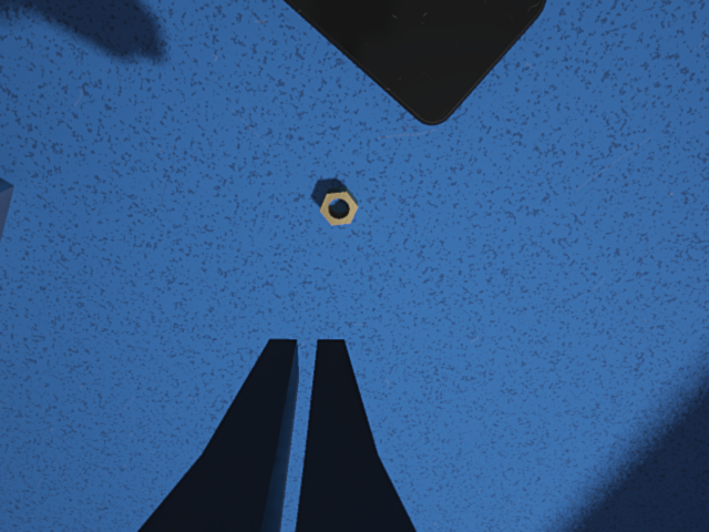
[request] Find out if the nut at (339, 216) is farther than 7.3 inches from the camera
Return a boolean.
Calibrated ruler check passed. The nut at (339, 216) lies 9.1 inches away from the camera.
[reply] true
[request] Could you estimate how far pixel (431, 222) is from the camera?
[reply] Depth: 9.4 inches.
